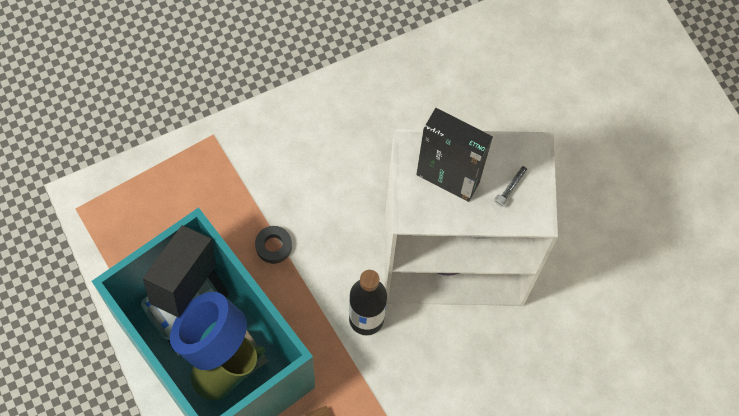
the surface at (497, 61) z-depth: 2.37m
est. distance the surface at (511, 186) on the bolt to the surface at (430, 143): 0.17m
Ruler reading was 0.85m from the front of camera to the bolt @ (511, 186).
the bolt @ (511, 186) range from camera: 0.85m
